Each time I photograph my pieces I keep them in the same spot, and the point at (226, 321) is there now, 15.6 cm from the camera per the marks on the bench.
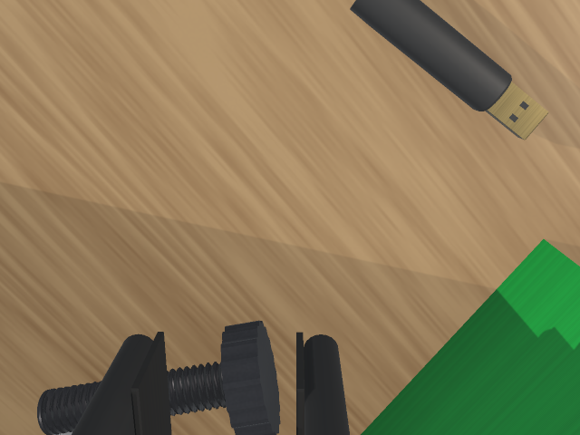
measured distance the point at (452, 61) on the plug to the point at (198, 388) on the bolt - 9.7 cm
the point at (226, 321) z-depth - 15.6 cm
